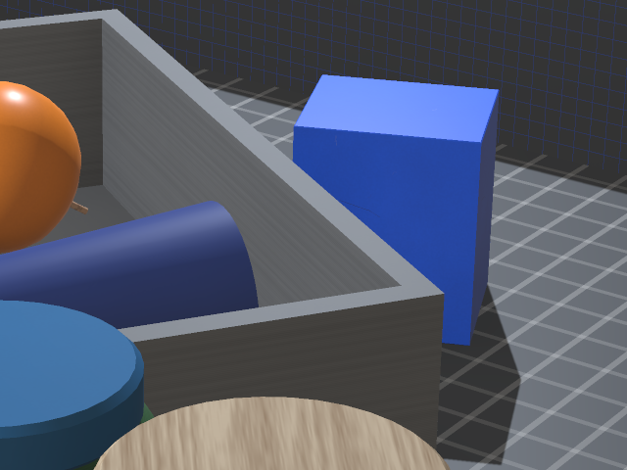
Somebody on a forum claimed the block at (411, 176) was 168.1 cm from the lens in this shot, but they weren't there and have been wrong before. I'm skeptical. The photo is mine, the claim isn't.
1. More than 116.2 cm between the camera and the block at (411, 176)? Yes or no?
no
